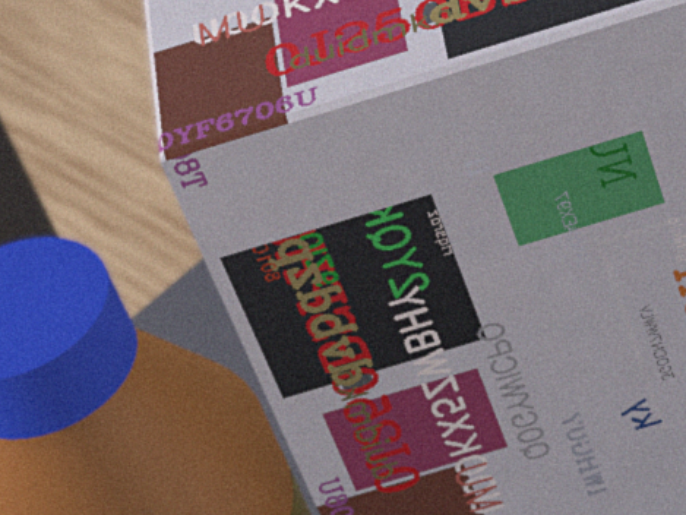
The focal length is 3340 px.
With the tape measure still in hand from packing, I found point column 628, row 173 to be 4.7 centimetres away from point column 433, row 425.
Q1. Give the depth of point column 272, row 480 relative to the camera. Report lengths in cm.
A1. The distance from the camera to point column 272, row 480 is 52.8 centimetres.

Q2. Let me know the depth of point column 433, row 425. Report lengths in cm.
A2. The distance between the lens and point column 433, row 425 is 43.8 centimetres.

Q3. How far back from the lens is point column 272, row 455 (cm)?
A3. Measured from the camera, point column 272, row 455 is 53 centimetres away.

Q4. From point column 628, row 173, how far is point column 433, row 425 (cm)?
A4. As the crow flies, point column 628, row 173 to point column 433, row 425 is 4.7 centimetres.

